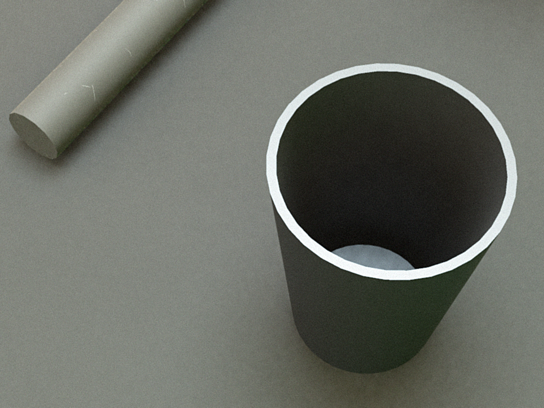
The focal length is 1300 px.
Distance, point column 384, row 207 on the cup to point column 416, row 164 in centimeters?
3.2 cm
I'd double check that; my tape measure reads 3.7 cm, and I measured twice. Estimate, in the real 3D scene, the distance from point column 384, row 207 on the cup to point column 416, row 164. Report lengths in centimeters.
3.7 cm
